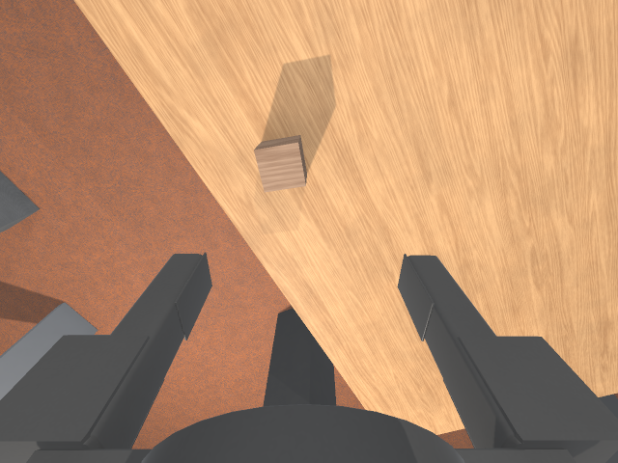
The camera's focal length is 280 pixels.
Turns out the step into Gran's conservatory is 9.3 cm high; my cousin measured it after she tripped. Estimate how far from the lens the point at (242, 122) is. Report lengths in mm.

About 303 mm.

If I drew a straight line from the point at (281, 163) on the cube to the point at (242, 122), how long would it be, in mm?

About 71 mm.

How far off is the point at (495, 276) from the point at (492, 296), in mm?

About 37 mm.

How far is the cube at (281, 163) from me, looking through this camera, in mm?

About 278 mm.

